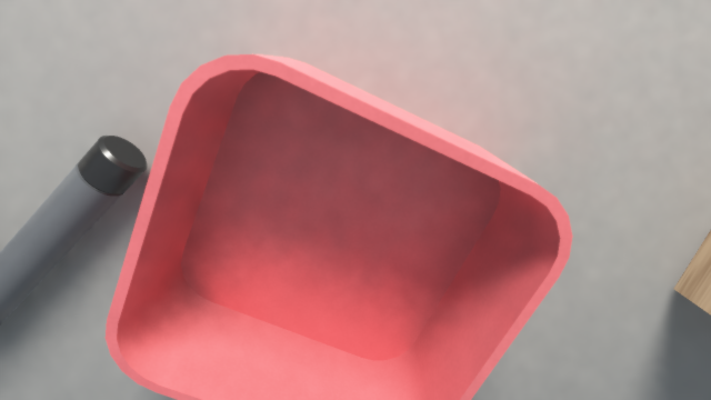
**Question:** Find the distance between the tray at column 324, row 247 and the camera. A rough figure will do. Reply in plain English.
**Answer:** The camera sees the tray at column 324, row 247 at a depth of 13 centimeters.

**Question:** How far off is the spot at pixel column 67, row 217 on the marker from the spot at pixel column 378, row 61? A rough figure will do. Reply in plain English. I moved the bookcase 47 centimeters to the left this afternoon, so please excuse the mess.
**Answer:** The vector from the spot at pixel column 67, row 217 on the marker to the spot at pixel column 378, row 61 has a length of 10 centimeters.

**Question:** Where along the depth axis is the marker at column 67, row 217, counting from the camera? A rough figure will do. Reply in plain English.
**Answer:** The range from the camera to the marker at column 67, row 217 is 11 centimeters.

